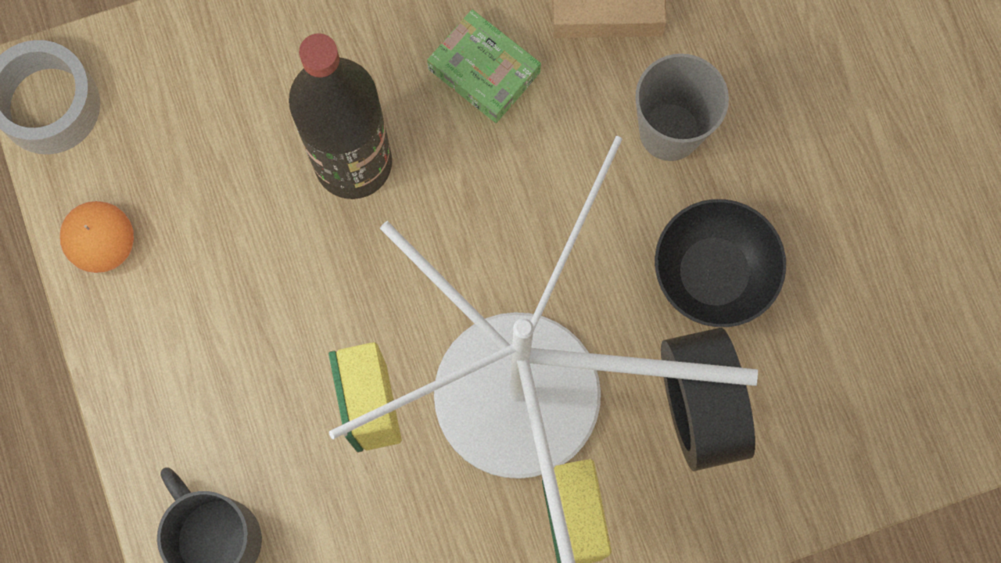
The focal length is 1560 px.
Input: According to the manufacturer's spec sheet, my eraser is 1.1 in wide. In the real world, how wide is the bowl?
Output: 4.8 in
